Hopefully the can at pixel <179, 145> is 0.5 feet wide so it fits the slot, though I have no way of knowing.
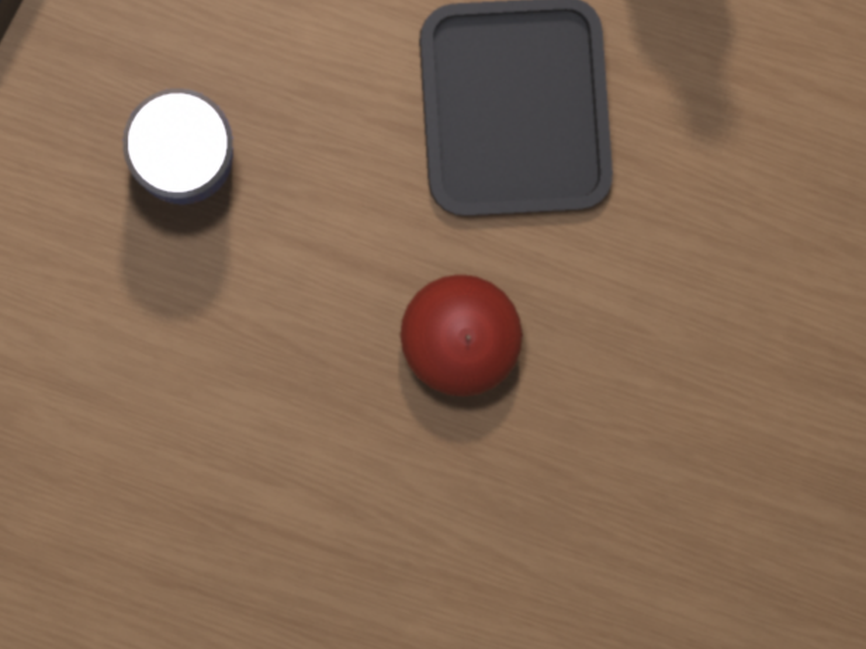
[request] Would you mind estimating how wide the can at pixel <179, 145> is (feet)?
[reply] 0.2
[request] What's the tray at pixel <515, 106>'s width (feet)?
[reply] 0.4
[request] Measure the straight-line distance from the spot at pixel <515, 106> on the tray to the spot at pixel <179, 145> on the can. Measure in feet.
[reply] 0.8
